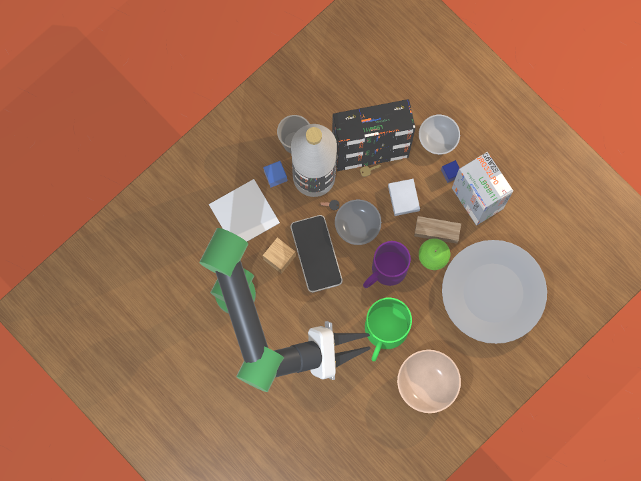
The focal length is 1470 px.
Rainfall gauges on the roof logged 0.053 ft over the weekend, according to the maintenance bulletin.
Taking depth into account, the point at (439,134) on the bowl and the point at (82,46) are 4 ft apart.
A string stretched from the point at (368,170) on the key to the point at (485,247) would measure 1 ft.
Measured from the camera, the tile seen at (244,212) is 10 ft away.
